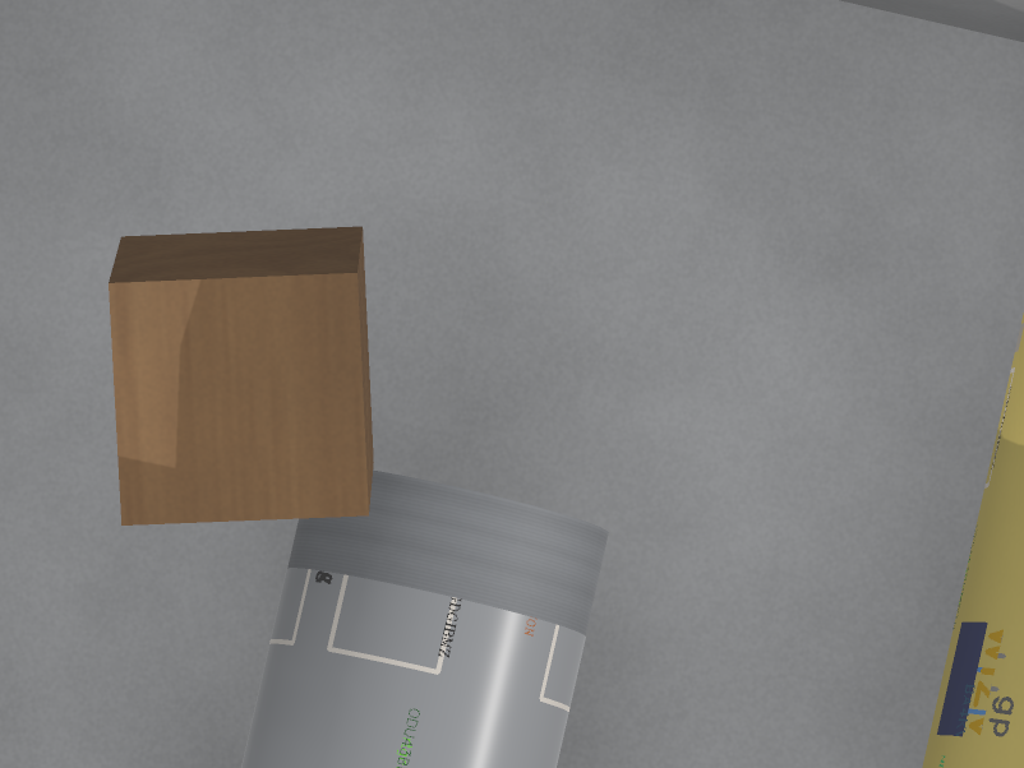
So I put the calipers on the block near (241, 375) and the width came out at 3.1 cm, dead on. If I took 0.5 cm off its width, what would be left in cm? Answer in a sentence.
It works out to 2.6 cm.
